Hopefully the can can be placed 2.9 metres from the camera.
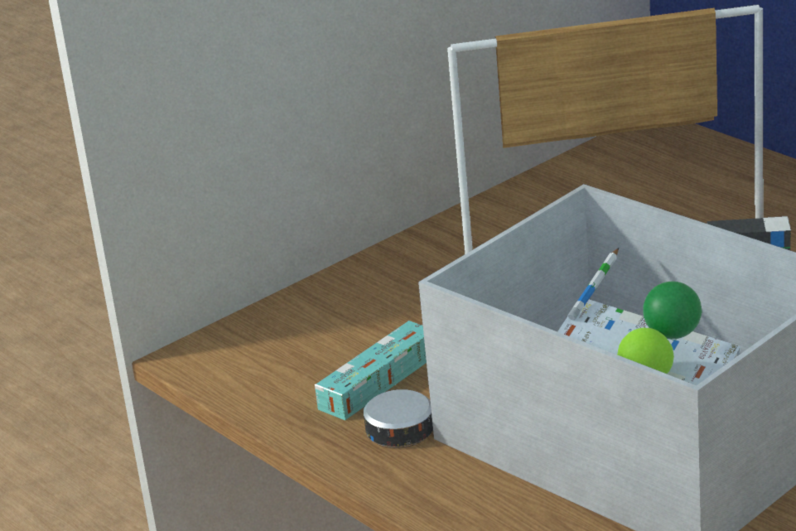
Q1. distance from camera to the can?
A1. 2.46 metres

